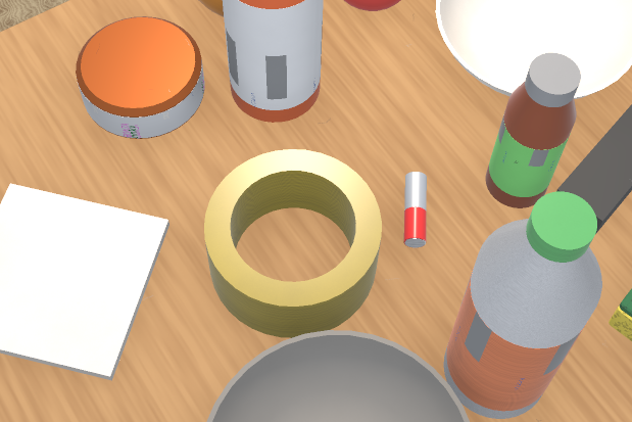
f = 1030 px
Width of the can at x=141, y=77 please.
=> I'd say 82 mm.
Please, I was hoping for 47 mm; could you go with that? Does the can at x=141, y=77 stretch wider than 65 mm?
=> Yes.
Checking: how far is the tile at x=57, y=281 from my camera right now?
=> It's 639 mm away.
